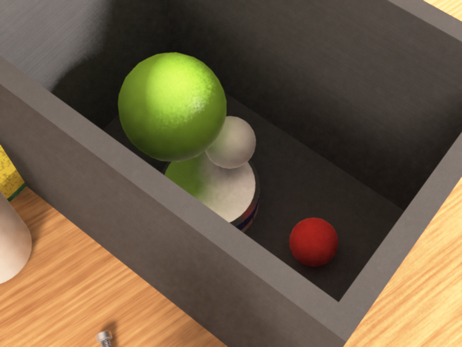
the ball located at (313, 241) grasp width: 3.9cm
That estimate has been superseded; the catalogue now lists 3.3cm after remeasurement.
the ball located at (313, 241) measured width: 3.3cm
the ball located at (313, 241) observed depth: 43.7cm
